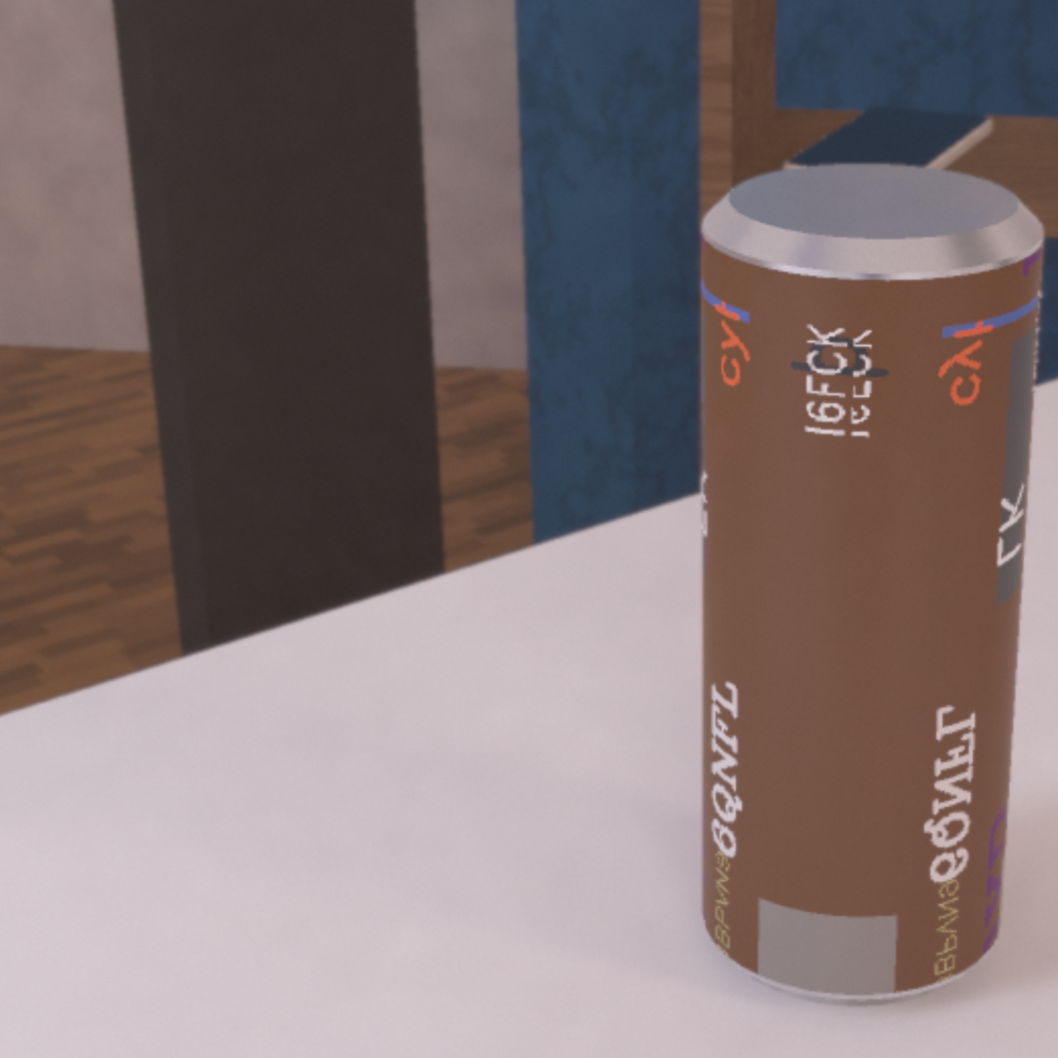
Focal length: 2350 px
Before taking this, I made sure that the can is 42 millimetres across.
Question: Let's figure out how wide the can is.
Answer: 42 millimetres

